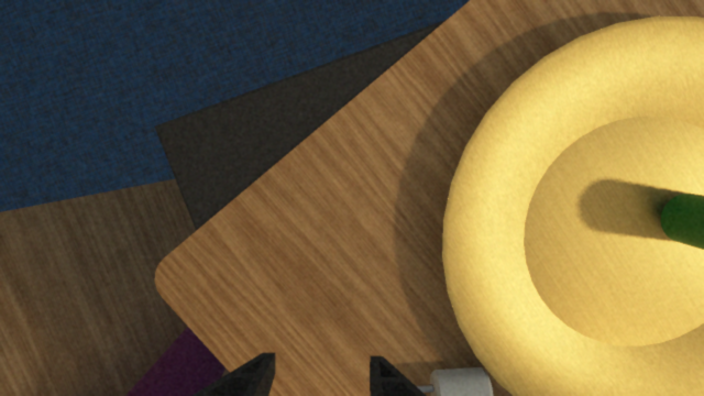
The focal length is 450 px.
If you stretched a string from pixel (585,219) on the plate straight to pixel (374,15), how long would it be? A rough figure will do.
87 cm
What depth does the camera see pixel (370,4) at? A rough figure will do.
101 cm
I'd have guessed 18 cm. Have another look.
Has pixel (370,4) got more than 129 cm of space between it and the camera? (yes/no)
No
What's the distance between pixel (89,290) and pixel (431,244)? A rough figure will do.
49 cm
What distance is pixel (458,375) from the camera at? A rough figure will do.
25 cm
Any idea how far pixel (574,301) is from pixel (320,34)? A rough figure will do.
89 cm
